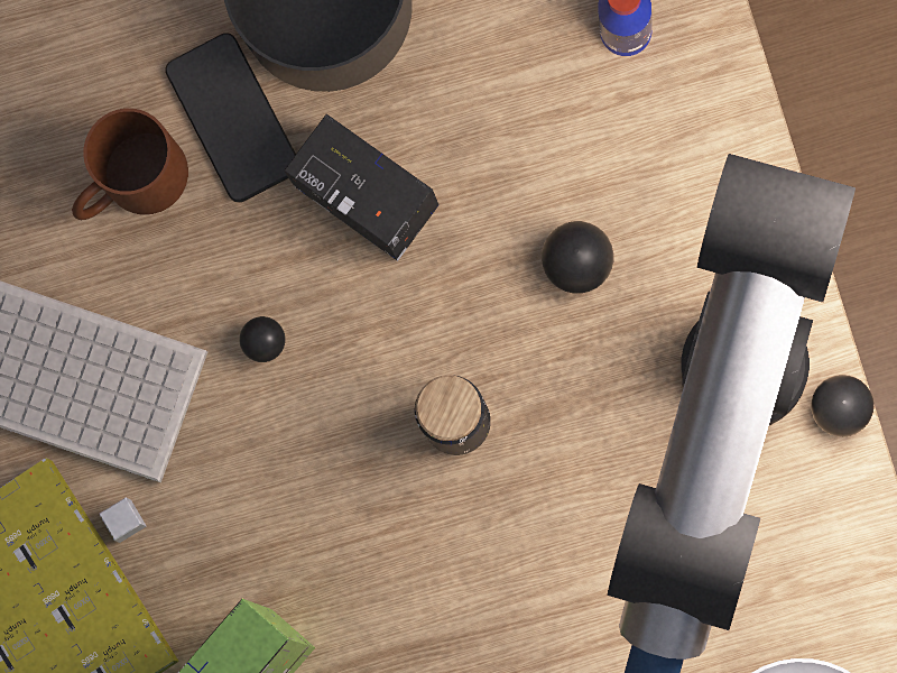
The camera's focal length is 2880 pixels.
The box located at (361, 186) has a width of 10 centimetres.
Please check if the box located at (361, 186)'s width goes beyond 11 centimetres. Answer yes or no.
No
